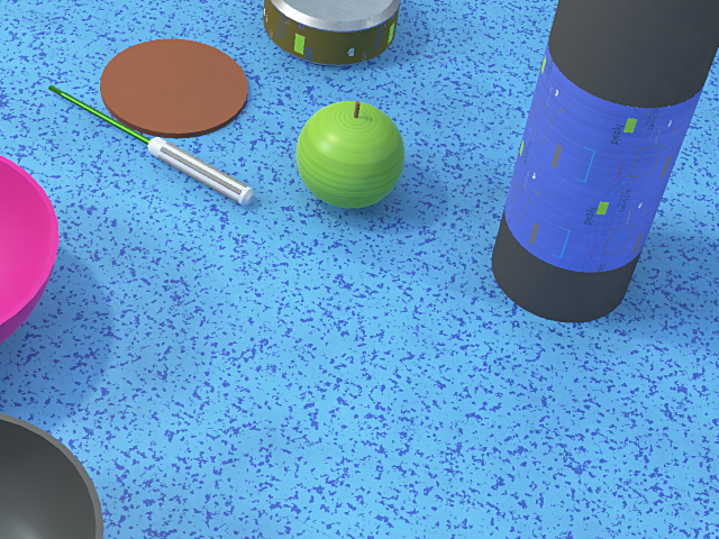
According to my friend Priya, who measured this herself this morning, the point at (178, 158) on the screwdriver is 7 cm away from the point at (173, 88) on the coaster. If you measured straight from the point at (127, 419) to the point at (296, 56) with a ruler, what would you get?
I get 29.6 cm.
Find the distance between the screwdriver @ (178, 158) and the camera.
That's 78.5 cm.
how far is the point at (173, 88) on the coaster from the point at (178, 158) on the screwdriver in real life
It's 7 cm, as stated.
